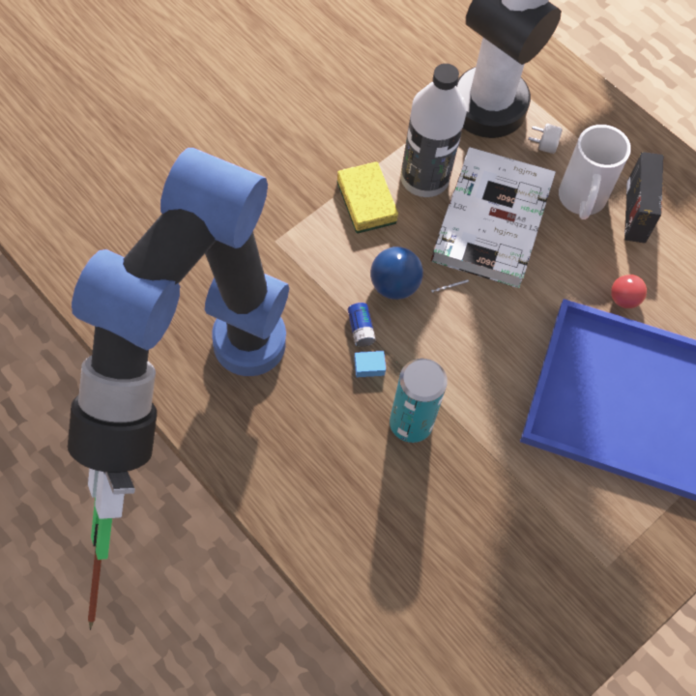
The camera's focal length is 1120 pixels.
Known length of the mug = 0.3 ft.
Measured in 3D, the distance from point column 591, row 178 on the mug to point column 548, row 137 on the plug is 0.3 ft.
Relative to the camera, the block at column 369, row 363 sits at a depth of 3.5 ft.
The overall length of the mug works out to 0.3 ft.
